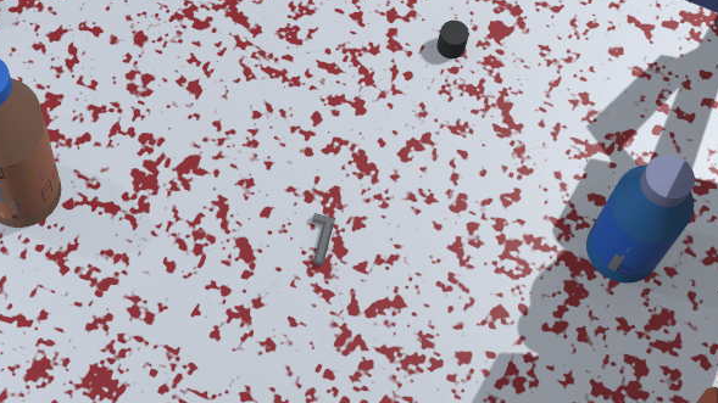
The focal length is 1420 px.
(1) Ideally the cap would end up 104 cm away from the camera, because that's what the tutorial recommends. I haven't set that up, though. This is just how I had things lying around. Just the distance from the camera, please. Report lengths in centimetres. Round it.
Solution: 103 cm
